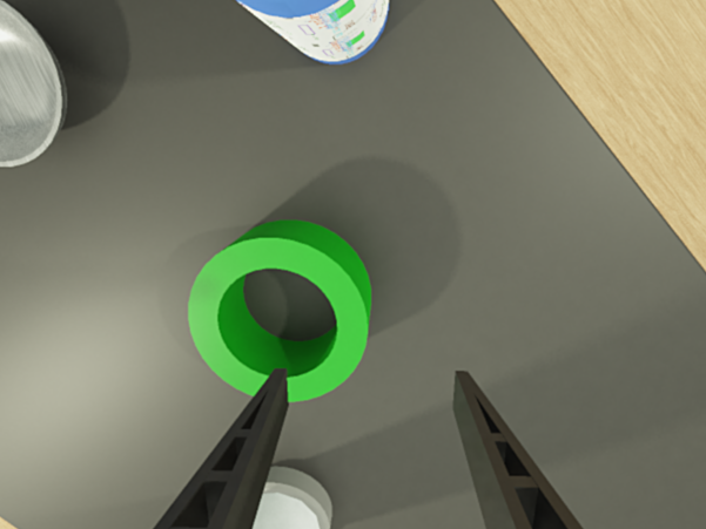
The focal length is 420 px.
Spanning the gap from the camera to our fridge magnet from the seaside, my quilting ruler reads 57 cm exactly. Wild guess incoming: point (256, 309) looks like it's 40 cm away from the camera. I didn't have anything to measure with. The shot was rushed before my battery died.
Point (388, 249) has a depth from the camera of 29 cm.
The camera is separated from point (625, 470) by 33 cm.
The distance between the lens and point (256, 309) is 32 cm.
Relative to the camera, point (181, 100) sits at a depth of 27 cm.
